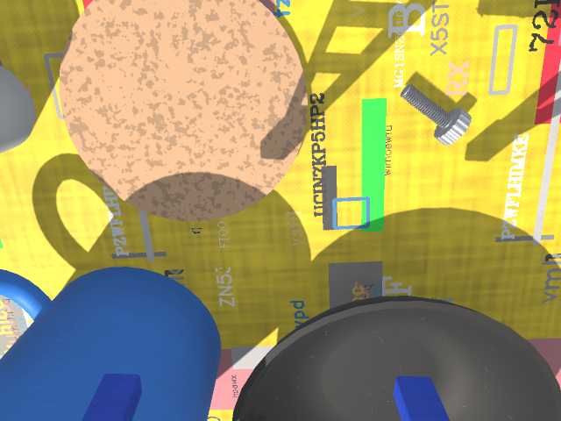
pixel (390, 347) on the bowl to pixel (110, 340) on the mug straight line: 13 cm.
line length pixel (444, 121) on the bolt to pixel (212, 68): 9 cm.
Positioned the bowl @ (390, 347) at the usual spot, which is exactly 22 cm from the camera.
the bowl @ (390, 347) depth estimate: 22 cm.
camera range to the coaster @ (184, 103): 18 cm.
